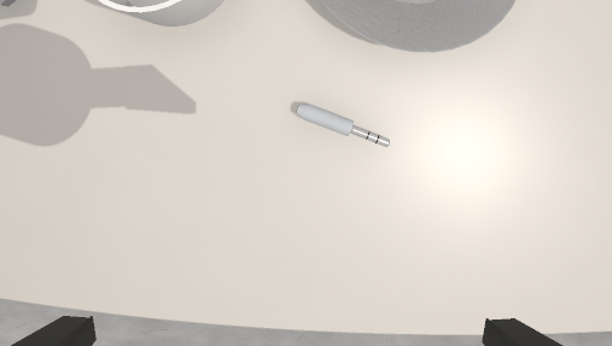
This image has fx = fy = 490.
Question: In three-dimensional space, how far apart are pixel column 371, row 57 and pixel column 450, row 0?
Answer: 7.3 cm.

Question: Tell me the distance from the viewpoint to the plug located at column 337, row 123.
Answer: 34.3 cm.

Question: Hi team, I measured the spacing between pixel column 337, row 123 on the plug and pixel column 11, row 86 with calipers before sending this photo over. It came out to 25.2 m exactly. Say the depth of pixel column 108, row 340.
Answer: 45.9 cm.

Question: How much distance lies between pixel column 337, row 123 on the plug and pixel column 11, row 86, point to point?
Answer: It looks closer to 25.2 cm, so I'd double-check that 25.2 m.

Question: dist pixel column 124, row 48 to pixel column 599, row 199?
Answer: 40.3 cm.

